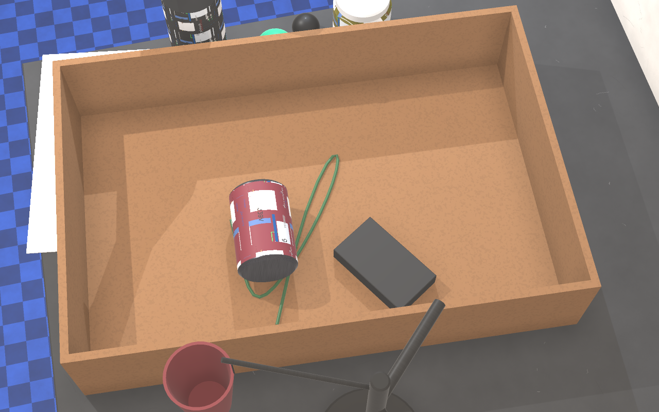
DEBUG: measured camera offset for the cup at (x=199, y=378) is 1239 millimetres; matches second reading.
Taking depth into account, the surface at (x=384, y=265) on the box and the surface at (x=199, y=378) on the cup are 393 millimetres apart.
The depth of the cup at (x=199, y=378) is 1239 millimetres.
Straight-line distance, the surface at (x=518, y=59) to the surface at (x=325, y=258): 454 millimetres.
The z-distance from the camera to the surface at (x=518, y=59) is 1588 millimetres.
